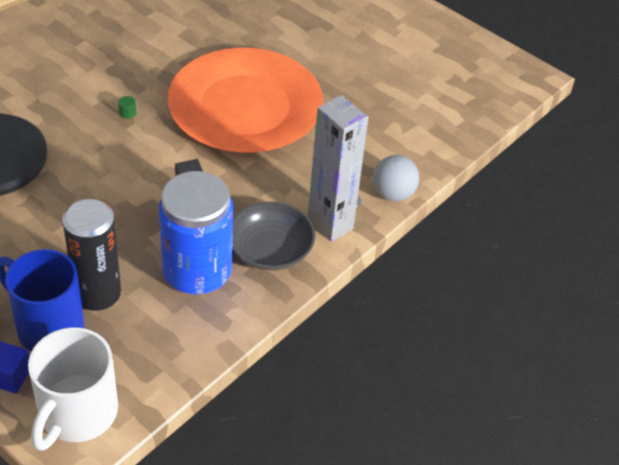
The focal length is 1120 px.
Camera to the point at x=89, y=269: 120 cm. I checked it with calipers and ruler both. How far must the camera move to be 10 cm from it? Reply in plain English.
It works out to 110 cm.
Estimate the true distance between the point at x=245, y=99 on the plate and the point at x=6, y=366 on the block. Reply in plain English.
A string stretched from the point at x=245, y=99 on the plate to the point at x=6, y=366 on the block would measure 51.9 cm.
